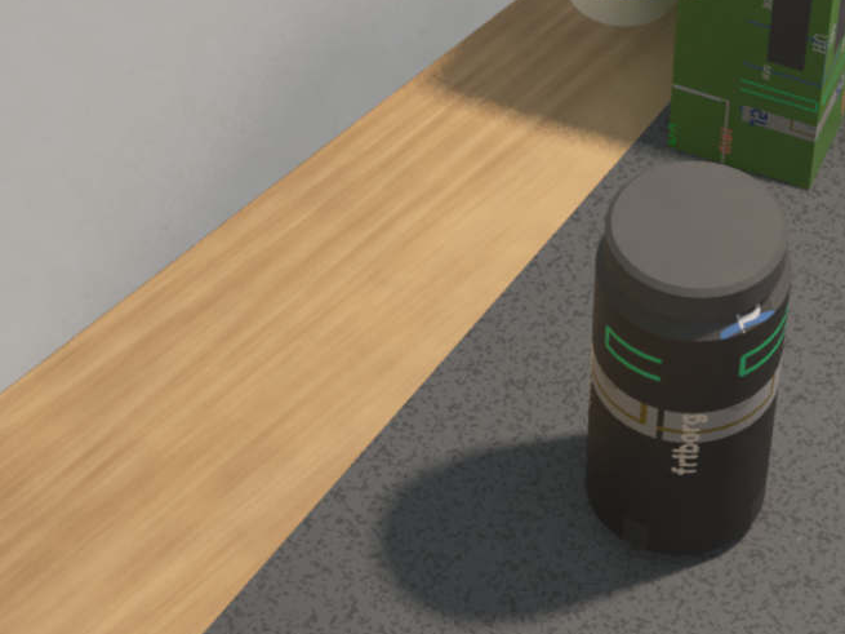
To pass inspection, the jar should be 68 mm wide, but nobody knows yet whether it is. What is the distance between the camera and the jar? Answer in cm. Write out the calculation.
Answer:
Physical size ≈ 6.2 cm
Edge pixels: (591, 353), (781, 363)
Size in pixels = √((781 − 591)² + (363 − 353)²) = 190 px
Focal length ≈ 2990 px
Distance = focal length × physical size ÷ size in pixels = 2990 × 6.2 ÷ 190 = 97.6 cm
